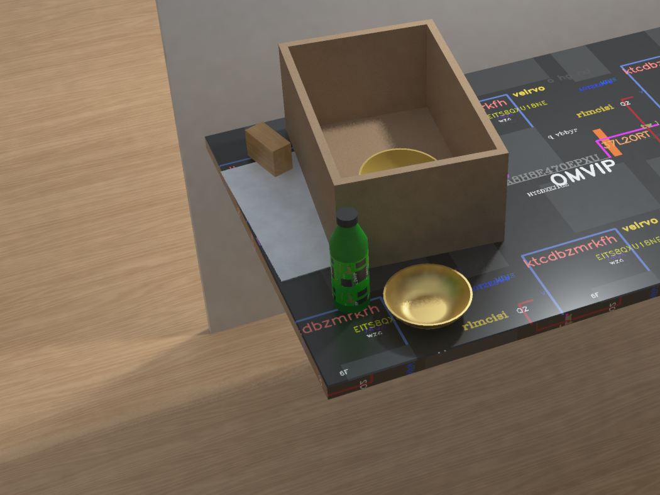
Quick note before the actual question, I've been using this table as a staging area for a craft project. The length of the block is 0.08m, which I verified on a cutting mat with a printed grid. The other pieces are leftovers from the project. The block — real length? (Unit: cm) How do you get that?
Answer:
Physical span = 8.0 cm (your figure)
No estimate is needed, so the answer is 8.0 cm.
